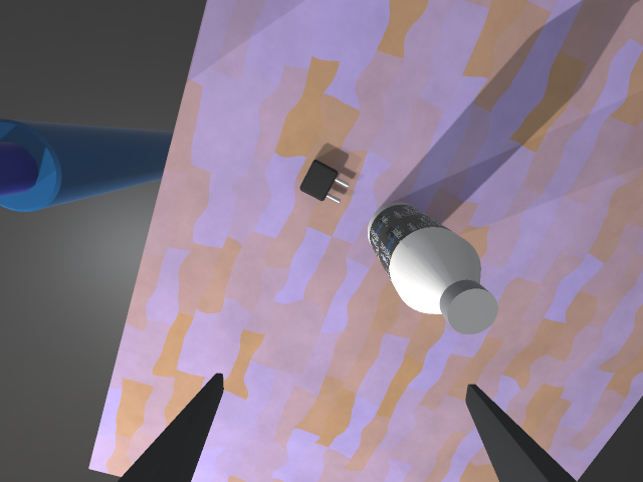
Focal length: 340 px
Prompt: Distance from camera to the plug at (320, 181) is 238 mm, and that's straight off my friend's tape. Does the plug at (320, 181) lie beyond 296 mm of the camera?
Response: No.

